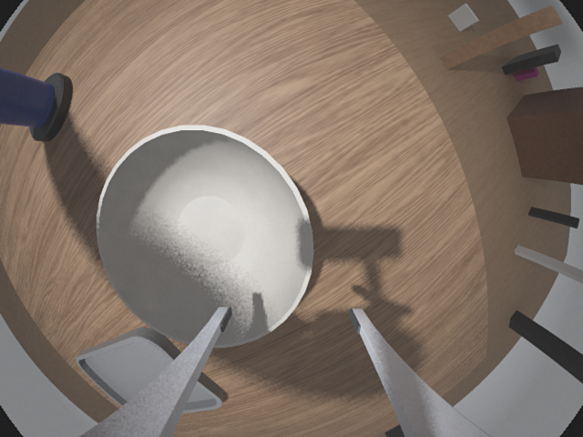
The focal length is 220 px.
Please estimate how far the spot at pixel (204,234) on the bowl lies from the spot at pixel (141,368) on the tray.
0.247m

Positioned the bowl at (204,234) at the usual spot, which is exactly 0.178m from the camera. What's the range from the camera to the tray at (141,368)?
0.203m

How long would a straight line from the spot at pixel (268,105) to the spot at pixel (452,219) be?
0.24m

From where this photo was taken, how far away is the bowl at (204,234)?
0.178m

